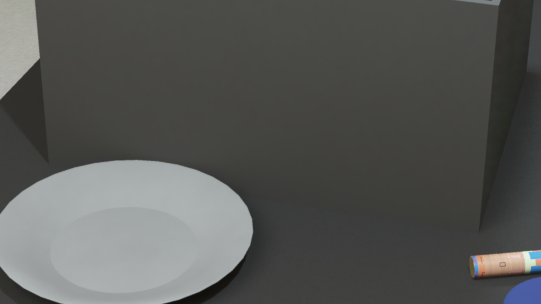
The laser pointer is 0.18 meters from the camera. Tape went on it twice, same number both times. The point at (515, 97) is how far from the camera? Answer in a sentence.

It's 1.5 meters away.

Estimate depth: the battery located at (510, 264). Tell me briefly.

Looks like 1.28 meters.

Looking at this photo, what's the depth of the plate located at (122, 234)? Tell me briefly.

Maybe 1.33 meters.

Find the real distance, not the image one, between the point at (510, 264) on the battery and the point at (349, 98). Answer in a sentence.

That's roughly 0.19 meters.

